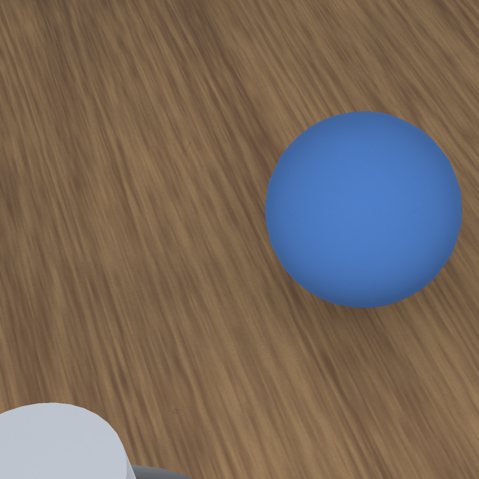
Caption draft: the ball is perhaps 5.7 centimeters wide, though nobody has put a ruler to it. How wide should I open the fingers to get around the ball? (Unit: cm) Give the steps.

Depth ≈ 35.1 cm
Edge pixels: (276, 166), (451, 254)
Size in the image = sqrt((451 - 276)^2 + (254 - 166)^2) = 196 px
Focal length ≈ 1290 px
Actual size = depth * size in the image / focal length = 35.1 * 196 / 1290 = 5.3 cm
